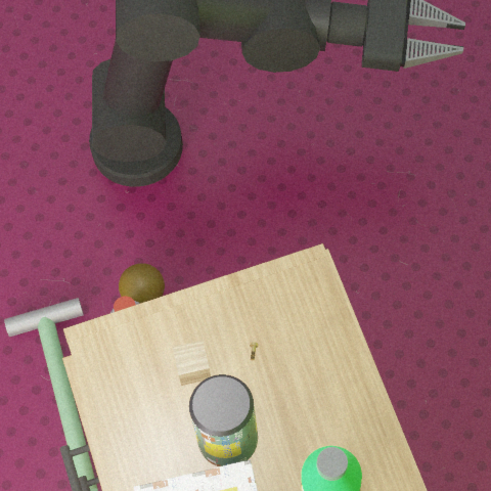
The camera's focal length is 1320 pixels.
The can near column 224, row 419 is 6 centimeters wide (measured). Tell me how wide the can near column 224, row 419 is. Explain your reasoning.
True size ≈ 6.0 cm (your figure)
There's nothing to calculate: the width is 6.0 cm.
